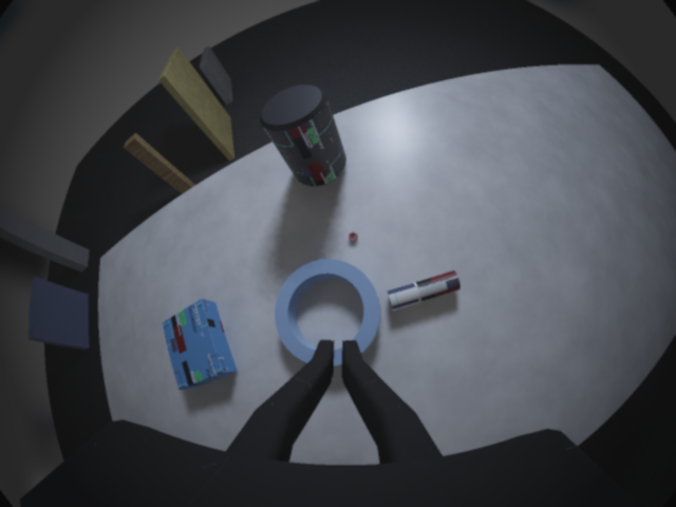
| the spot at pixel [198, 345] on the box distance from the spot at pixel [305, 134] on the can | 258 mm |
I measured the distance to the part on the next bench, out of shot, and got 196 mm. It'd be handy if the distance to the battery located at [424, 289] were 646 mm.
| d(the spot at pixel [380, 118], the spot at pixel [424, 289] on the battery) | 255 mm |
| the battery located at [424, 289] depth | 228 mm |
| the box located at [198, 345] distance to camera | 252 mm |
